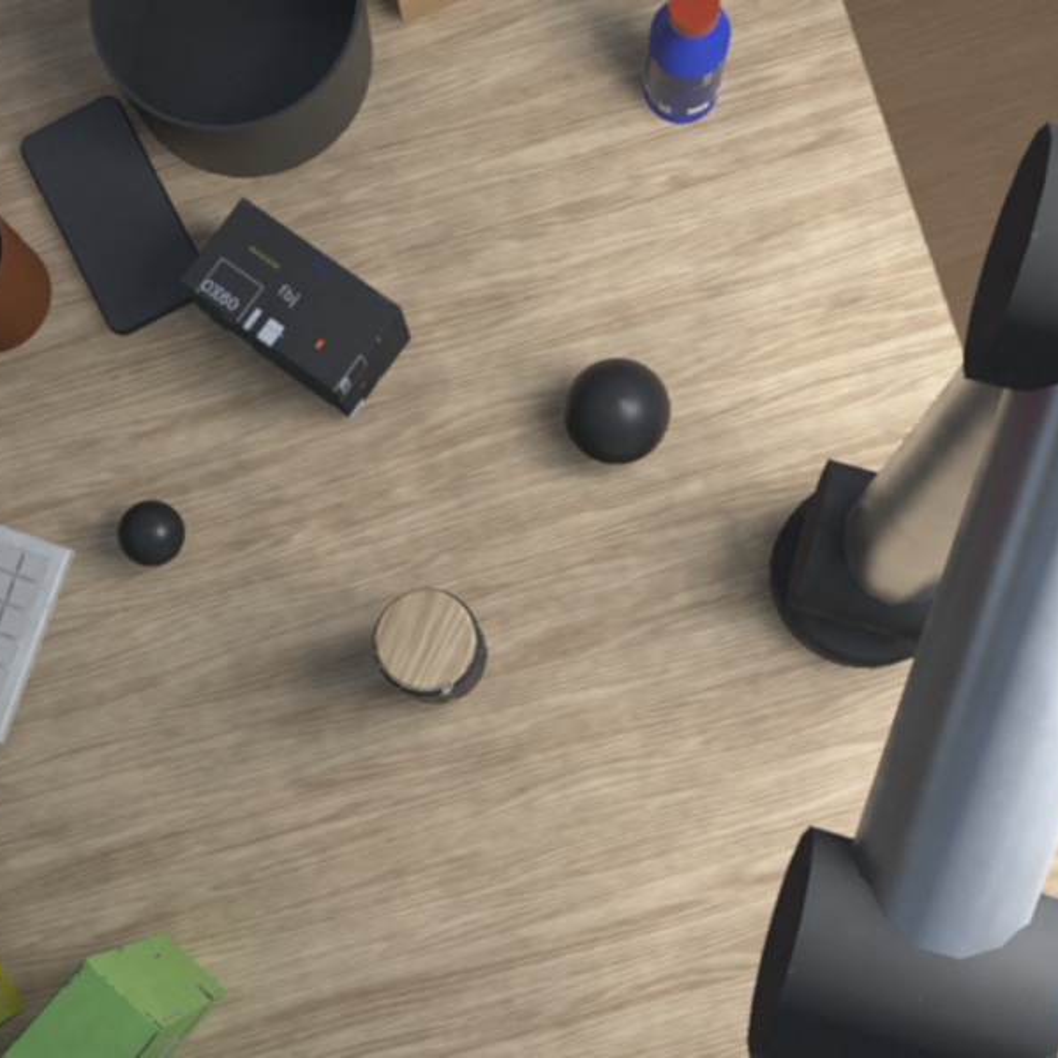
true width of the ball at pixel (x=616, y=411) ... 64mm
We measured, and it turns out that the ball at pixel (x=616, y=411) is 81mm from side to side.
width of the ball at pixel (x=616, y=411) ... 81mm
